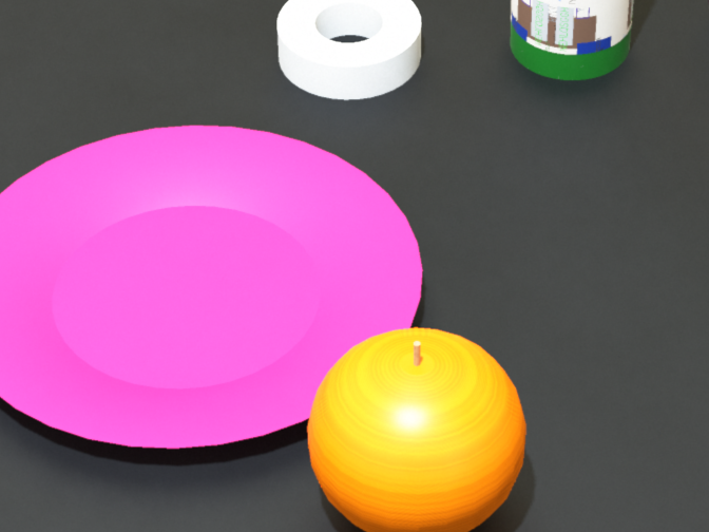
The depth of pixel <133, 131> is 109.5 centimeters.
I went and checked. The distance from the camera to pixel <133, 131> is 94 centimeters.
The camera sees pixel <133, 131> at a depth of 94 centimeters.
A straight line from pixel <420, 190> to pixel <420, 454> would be 19.3 centimeters long.
